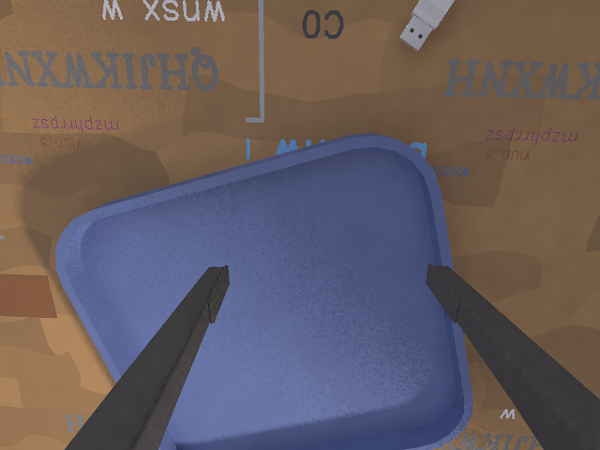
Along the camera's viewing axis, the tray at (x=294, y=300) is 9.4 in out.
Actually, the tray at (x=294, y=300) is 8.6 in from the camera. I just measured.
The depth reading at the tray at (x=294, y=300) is 8.6 in.
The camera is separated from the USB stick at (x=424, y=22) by 6.5 in.
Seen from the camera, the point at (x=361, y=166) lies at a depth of 7.5 in.
